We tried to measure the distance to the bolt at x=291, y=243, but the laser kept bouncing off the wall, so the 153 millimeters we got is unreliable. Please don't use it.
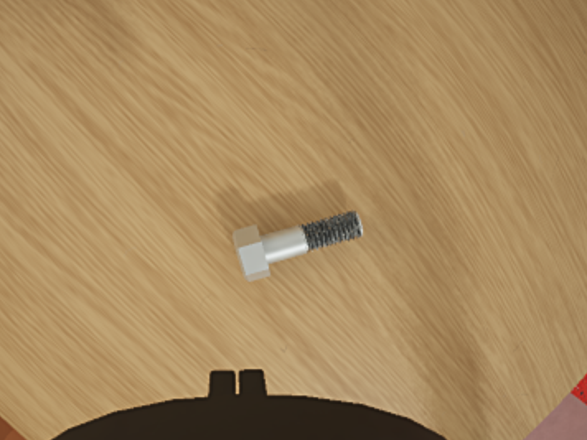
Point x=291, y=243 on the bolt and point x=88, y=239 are 115 millimeters apart.
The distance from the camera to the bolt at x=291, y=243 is 209 millimeters.
